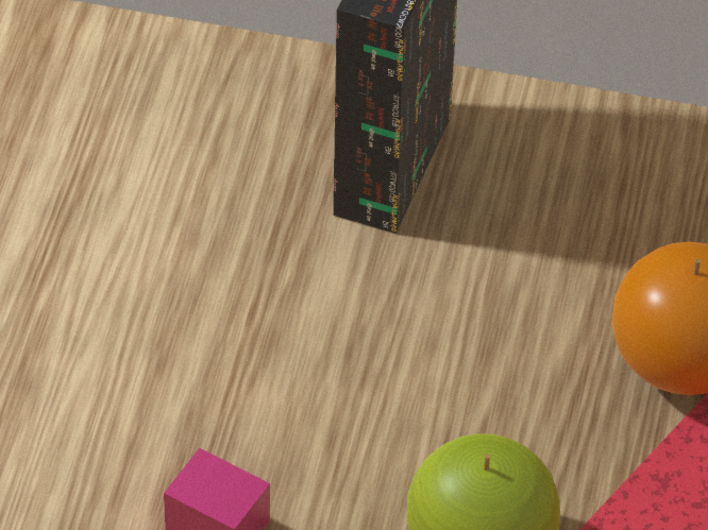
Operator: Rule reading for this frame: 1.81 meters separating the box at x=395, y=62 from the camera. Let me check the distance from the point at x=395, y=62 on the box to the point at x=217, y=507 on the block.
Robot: 0.25 meters
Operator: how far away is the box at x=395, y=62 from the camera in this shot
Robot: 1.81 meters
